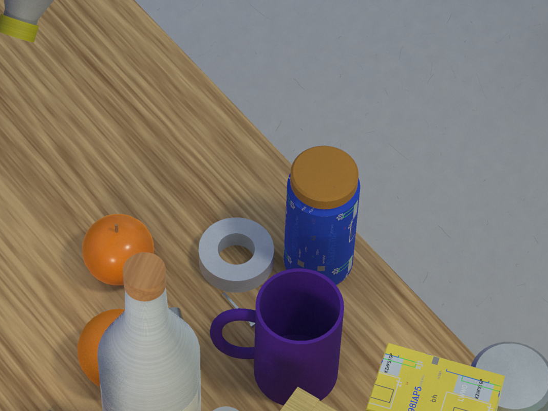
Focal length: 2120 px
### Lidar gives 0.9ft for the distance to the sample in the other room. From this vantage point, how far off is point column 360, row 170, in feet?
9.1ft

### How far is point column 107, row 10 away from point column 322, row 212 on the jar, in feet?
1.2ft

